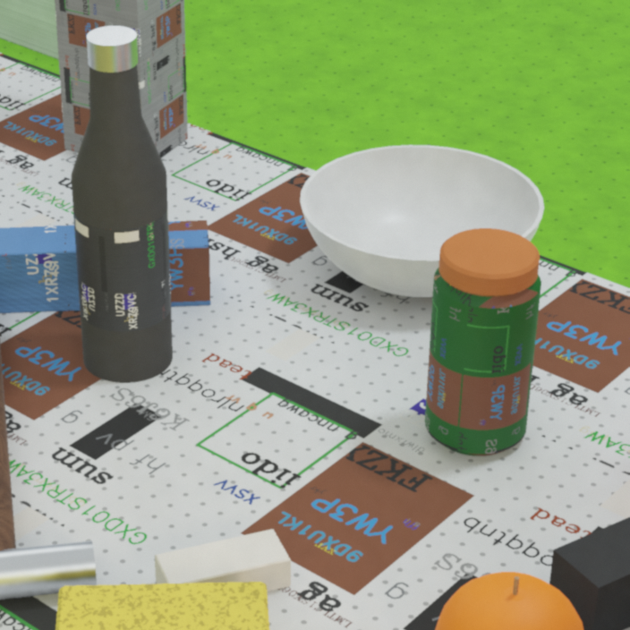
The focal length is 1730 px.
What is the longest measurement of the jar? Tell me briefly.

About 138 millimetres.

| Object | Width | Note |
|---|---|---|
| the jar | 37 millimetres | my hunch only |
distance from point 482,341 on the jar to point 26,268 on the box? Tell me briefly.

Looks like 340 millimetres.

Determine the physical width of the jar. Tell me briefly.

61 millimetres or so.

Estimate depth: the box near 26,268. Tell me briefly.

Estimated at 1192 millimetres.

